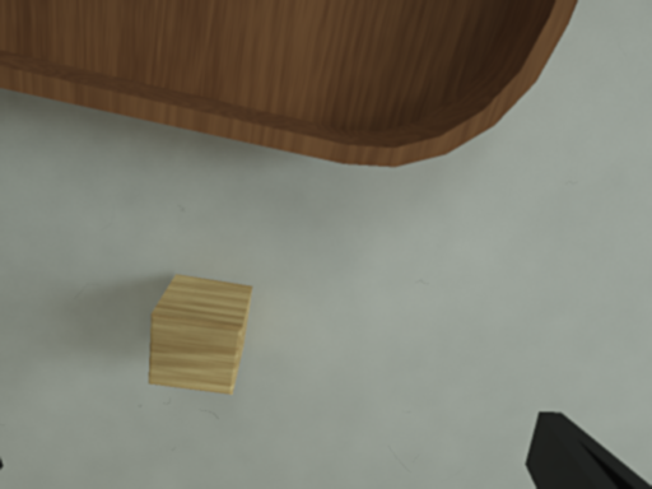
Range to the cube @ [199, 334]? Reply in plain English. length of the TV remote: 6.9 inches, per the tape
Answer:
Relative to the camera, the cube @ [199, 334] sits at a depth of 4.9 inches.
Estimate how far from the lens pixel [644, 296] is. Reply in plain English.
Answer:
In camera coordinates, pixel [644, 296] has a depth of 6.1 inches.
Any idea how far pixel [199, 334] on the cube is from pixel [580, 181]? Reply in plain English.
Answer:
The segment joining pixel [199, 334] on the cube and pixel [580, 181] has a length of 5.1 inches.
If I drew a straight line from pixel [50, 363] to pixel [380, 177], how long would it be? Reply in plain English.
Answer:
From pixel [50, 363] to pixel [380, 177] it is 5.5 inches.
